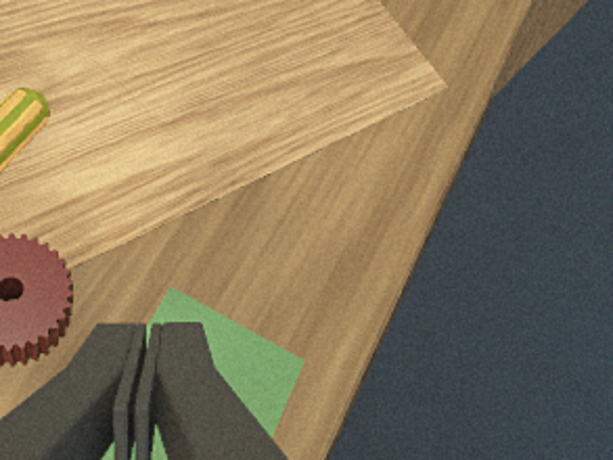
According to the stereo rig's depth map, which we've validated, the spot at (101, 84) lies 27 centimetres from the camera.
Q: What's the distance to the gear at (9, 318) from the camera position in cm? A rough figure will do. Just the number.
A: 20
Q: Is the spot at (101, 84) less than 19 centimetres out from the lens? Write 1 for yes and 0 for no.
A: 0
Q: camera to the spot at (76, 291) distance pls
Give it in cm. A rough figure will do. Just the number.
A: 23
